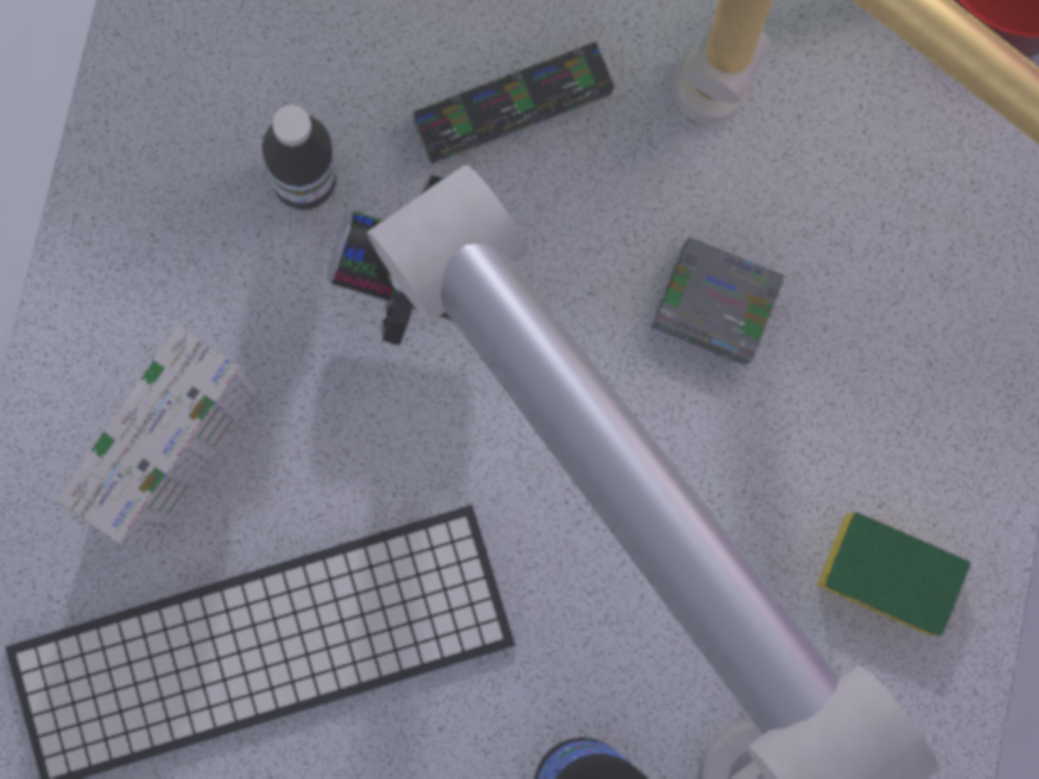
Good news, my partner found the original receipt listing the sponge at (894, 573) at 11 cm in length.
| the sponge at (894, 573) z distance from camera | 167 cm |
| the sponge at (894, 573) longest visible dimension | 11 cm |
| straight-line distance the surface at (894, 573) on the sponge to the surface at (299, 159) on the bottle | 61 cm |
